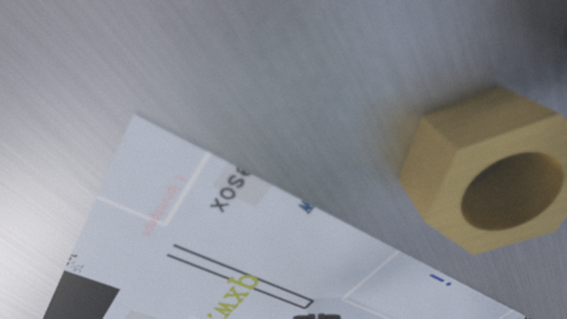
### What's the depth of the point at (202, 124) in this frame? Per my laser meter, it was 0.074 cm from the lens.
It looks closer to 0.074 m, so I'd double-check that 0.074 cm.

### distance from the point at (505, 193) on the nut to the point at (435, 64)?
0.038 m

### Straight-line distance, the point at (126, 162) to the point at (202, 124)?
0.023 m

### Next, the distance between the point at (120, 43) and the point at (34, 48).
0.018 m

